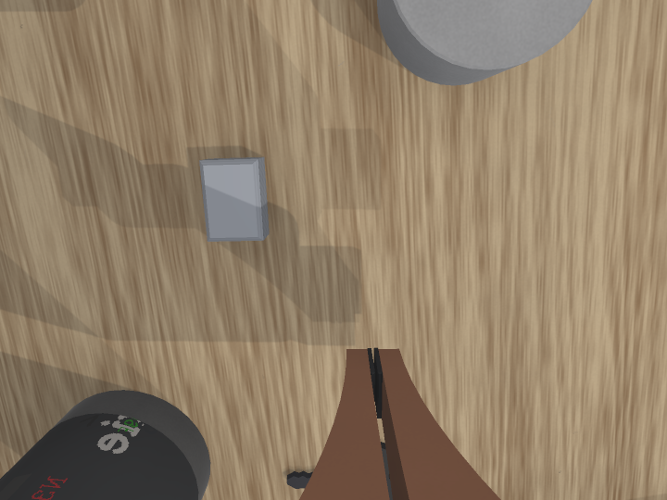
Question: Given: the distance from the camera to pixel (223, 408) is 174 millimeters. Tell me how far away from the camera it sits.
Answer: The depth is 174 millimeters.

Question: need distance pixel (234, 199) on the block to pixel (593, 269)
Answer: Straight line: 121 millimeters.

